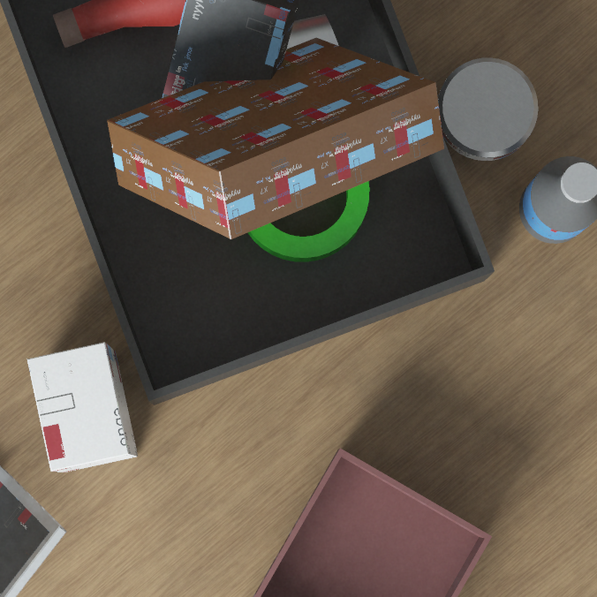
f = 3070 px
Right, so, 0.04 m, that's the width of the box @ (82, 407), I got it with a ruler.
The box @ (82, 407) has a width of 0.04 m.
